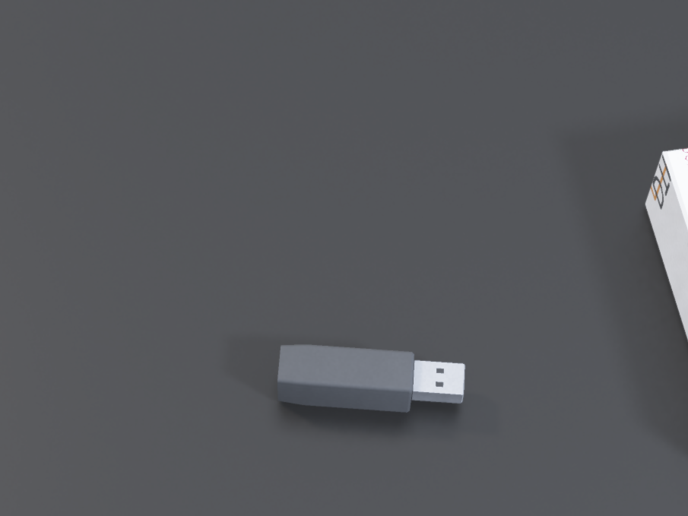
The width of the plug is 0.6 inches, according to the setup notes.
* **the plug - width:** 0.6 inches
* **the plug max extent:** 1.8 inches
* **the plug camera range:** 16.6 inches
